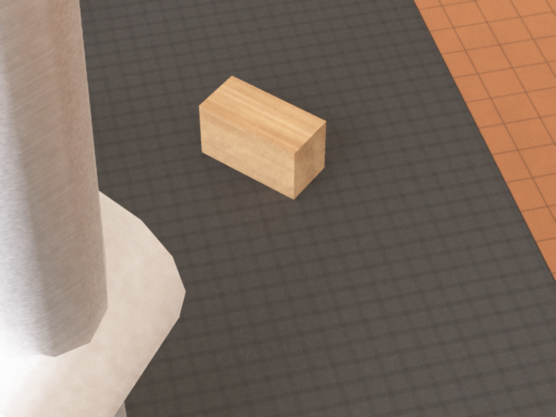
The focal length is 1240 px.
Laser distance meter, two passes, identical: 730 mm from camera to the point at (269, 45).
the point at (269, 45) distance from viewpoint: 730 mm
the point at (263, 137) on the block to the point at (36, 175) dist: 327 mm
